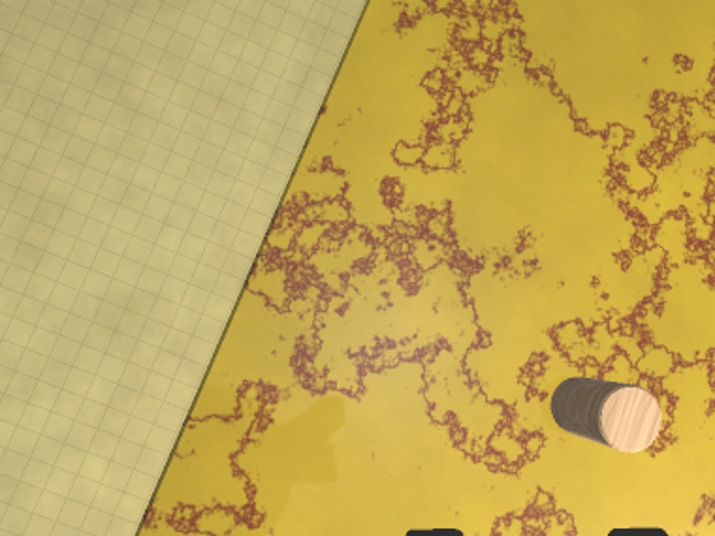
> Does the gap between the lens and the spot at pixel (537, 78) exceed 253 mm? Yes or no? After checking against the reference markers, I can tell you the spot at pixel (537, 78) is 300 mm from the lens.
Yes.
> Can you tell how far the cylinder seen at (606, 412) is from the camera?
240 mm.
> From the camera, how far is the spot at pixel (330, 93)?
292 mm.
